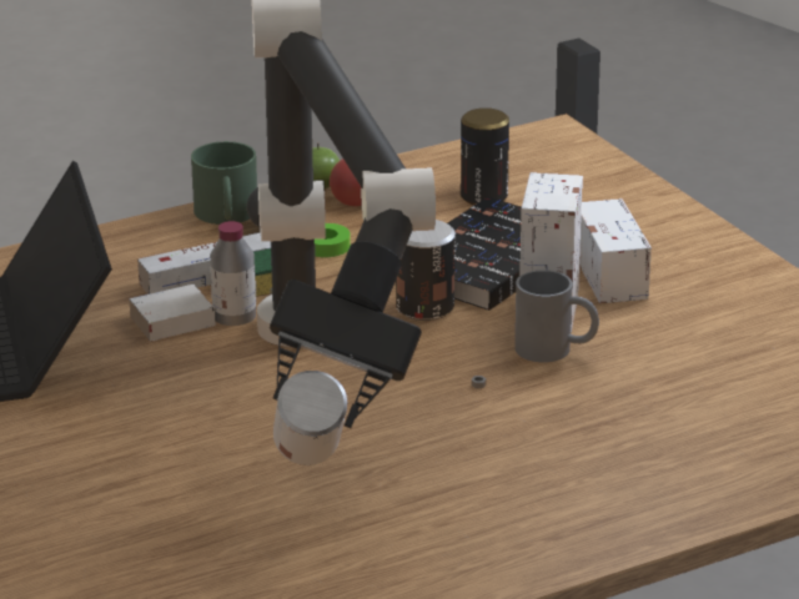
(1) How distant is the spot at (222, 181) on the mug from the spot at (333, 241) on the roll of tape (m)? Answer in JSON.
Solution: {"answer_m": 0.18}
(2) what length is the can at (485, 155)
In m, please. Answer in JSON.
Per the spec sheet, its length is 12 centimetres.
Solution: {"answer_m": 0.12}
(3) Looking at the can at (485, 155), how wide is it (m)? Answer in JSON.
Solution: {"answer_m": 0.06}
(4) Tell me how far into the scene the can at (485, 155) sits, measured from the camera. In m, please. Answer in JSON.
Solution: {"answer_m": 3.08}
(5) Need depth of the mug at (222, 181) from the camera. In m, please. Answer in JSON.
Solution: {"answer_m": 3.06}
